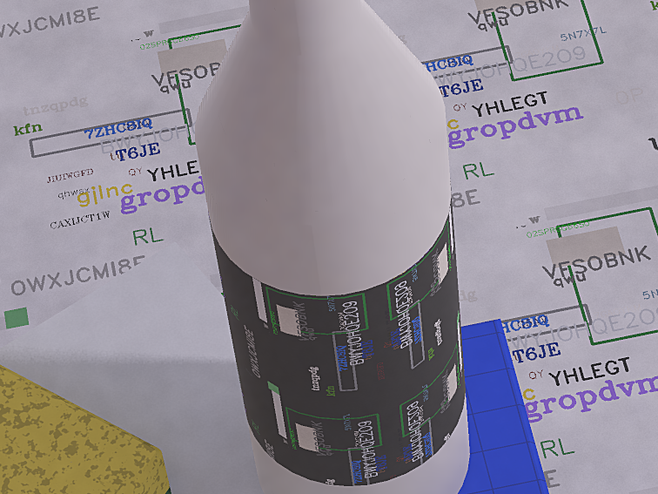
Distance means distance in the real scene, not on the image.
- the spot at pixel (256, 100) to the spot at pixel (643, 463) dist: 97.6 centimeters
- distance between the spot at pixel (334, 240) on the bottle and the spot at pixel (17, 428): 19.4 centimeters
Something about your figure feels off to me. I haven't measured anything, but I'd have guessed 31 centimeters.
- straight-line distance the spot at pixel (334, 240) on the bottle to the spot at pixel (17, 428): 19.4 centimeters
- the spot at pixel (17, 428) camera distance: 98.1 centimeters
